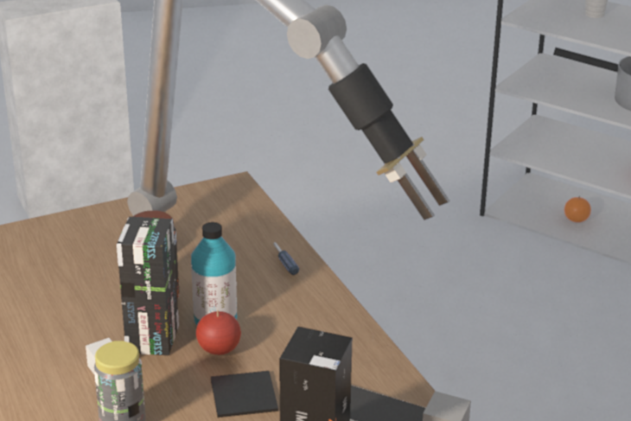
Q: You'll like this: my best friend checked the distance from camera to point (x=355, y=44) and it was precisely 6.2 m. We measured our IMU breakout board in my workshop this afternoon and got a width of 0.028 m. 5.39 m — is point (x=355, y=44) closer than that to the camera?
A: No
